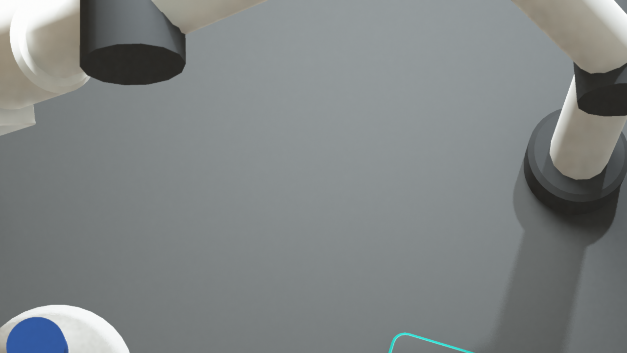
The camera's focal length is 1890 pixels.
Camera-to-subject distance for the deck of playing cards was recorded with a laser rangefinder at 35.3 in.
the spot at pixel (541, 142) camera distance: 51.1 in
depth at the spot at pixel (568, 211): 51.5 in
